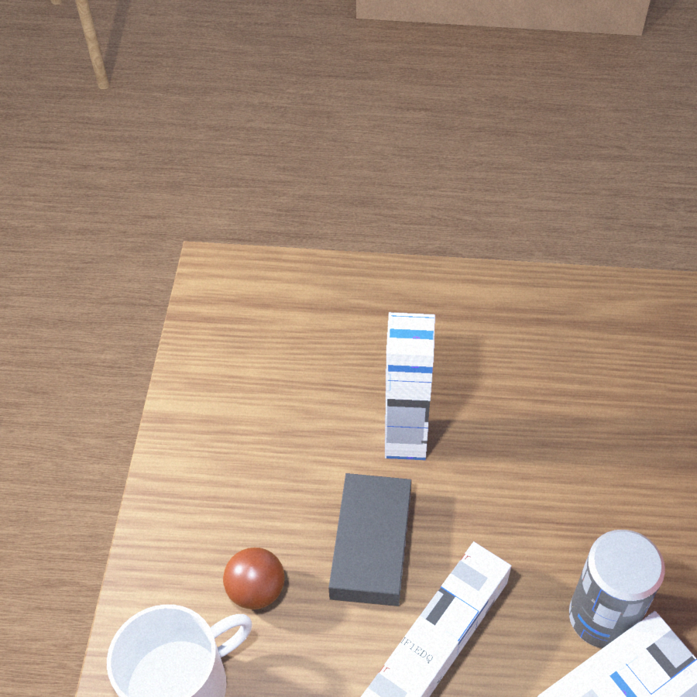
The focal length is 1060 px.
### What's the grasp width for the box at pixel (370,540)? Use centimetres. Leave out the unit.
6.7

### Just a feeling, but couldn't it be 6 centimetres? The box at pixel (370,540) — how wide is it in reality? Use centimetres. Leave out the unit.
6.7

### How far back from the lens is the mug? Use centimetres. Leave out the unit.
97.2

